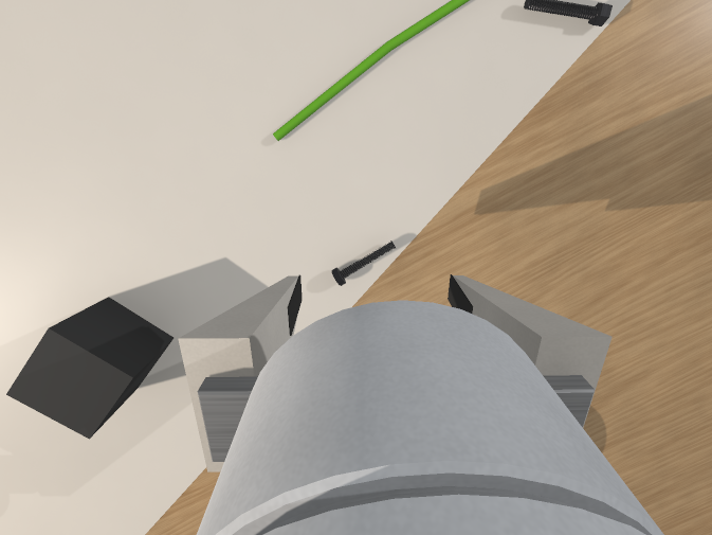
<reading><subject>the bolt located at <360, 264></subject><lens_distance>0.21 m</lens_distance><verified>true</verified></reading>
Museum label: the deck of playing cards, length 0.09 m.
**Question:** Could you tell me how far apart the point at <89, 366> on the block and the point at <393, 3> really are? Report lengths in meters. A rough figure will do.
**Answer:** 0.25

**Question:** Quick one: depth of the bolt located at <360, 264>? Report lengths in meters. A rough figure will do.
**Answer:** 0.21

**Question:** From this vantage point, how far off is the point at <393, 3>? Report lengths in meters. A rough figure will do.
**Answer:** 0.18

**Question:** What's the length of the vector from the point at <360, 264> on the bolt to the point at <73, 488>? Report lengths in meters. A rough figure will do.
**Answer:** 0.26

